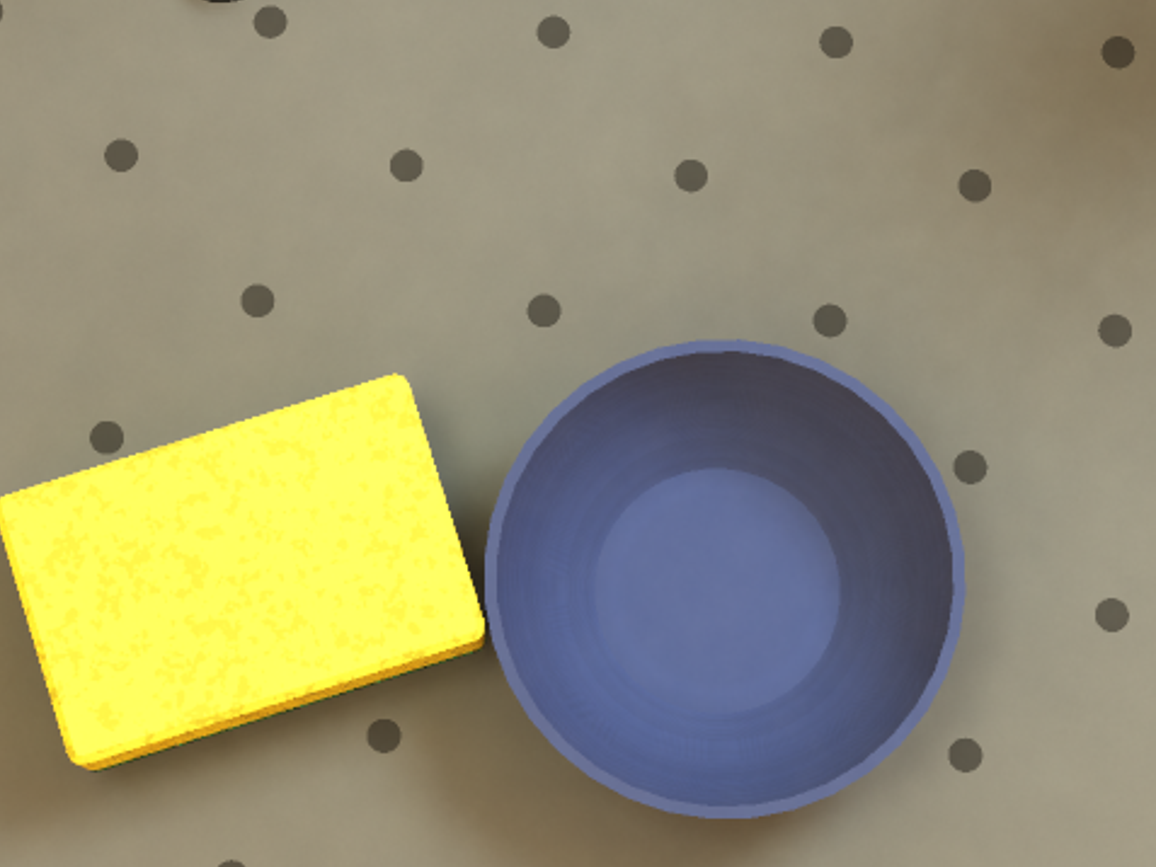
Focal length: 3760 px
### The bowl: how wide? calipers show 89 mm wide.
89 mm.

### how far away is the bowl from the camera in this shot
725 mm.

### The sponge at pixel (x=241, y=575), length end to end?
80 mm.

